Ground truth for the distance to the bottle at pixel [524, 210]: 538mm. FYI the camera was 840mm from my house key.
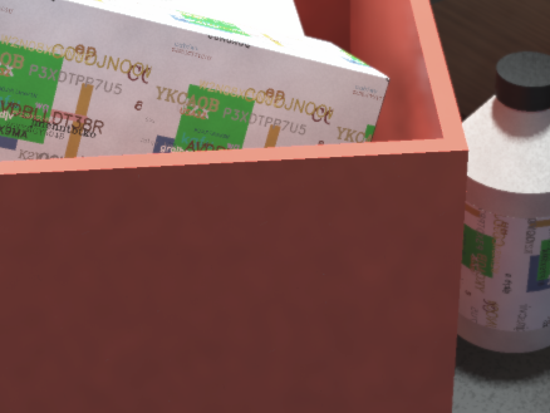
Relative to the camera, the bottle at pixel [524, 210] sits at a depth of 538mm.
